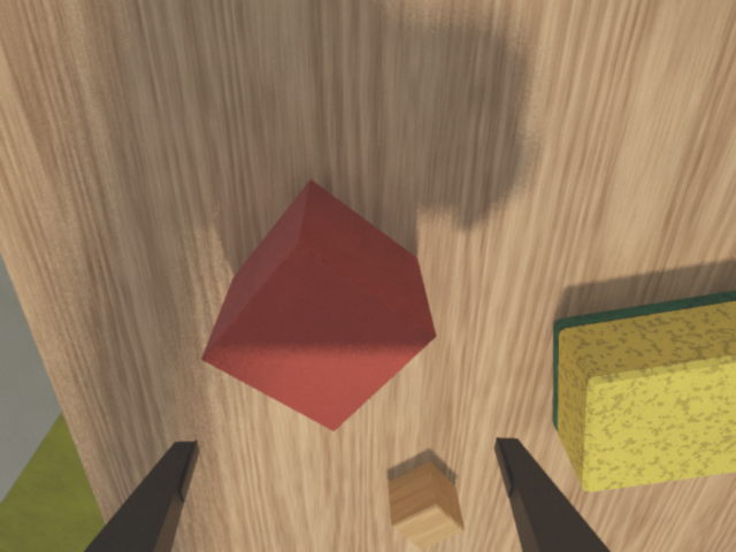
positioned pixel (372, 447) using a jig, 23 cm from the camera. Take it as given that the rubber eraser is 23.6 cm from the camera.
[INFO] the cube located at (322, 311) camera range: 13.6 cm
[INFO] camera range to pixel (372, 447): 23 cm
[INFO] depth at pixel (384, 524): 25.8 cm
